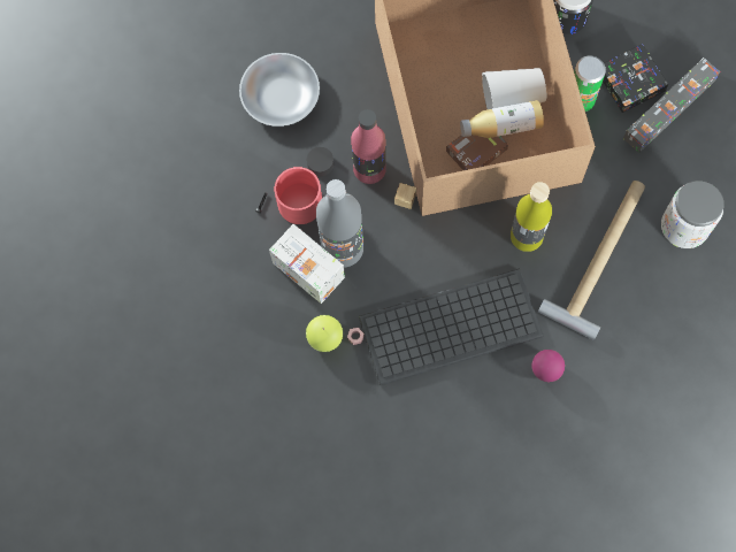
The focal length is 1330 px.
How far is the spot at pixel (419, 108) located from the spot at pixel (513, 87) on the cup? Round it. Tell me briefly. My estimate is 19 centimeters.
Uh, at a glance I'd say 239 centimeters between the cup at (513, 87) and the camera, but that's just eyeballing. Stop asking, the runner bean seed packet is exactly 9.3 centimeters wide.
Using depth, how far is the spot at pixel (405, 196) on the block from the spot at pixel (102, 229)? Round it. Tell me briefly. It's about 56 centimeters.
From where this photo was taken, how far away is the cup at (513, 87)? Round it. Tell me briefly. It's 240 centimeters away.
